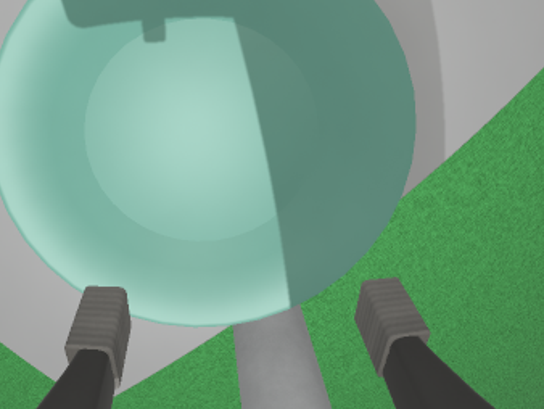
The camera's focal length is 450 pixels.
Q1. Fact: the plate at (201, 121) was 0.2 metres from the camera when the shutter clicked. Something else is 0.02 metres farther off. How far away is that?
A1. 0.22 metres

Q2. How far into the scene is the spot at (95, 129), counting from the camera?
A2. Roughly 0.193 metres

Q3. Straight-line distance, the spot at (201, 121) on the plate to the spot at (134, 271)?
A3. Roughly 0.085 metres

